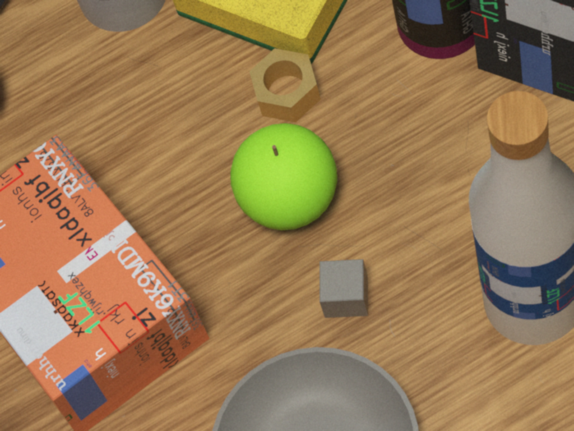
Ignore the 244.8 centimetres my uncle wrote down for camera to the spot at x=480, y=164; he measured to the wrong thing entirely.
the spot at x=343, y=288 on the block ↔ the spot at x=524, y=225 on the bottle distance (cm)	17.1
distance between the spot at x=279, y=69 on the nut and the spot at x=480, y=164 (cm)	14.3
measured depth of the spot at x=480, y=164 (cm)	127.4
